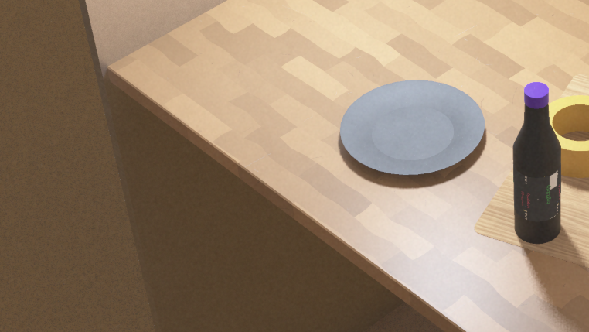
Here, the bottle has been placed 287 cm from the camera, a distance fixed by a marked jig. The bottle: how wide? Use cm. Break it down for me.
Depth = 287.0 cm, as given
Endpoints: (513, 162), (560, 162)
Span in pixels = 560 - 513 = 47 px
Focal length ≈ 1680 px
True span = depth × span in pixels / focal length = 287.0 × 47 / 1680 = 8.0 cm
